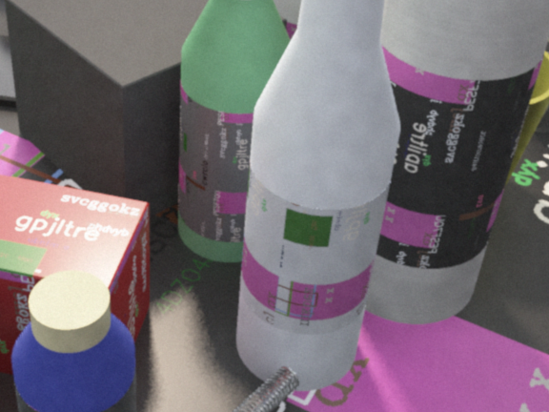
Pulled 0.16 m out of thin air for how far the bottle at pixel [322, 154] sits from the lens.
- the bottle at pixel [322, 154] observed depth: 0.361 m.
